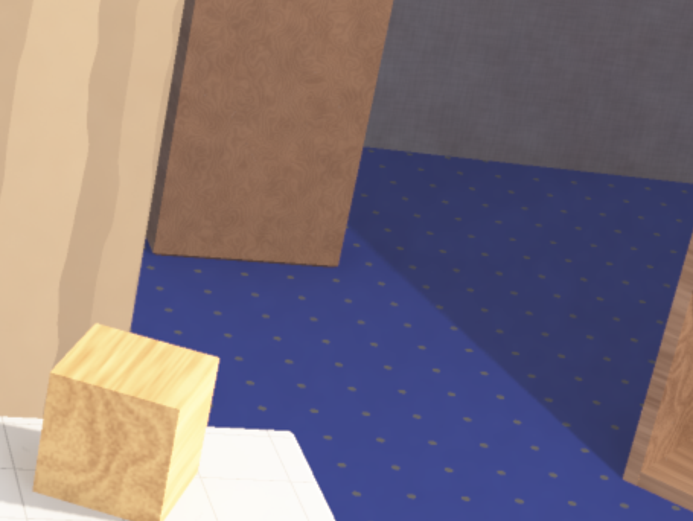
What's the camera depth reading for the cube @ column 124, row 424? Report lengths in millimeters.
502

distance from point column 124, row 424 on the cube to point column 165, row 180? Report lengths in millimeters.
1838

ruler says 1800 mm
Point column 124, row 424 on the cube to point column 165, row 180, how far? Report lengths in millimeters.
1800

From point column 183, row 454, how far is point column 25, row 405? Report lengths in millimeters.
308

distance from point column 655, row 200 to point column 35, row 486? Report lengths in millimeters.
2333

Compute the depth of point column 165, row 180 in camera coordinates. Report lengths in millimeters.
2283

